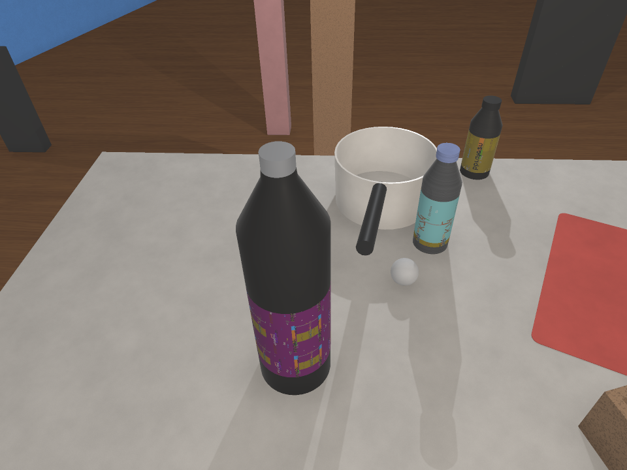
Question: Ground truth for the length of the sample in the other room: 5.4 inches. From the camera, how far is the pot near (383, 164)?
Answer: 34.6 inches

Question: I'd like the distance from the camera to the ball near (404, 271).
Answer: 25.8 inches

